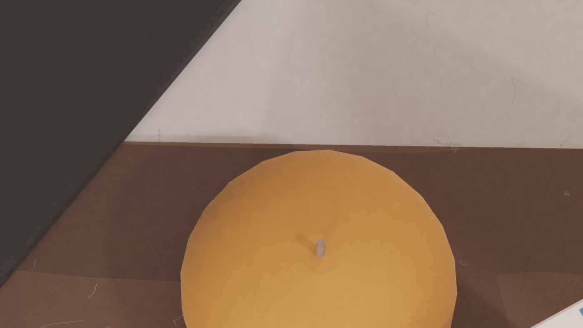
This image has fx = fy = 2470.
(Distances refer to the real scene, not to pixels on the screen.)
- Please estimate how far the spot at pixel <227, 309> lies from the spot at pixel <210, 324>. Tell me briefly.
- 0.3 inches
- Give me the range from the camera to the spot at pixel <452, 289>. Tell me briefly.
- I'd estimate 27.7 inches.
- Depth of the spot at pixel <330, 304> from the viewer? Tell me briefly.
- Estimated at 26.7 inches.
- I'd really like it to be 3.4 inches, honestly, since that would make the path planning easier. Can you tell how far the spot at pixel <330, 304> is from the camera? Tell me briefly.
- Its depth is about 26.7 inches.
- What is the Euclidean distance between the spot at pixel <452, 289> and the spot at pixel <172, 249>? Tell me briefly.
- 3.9 inches
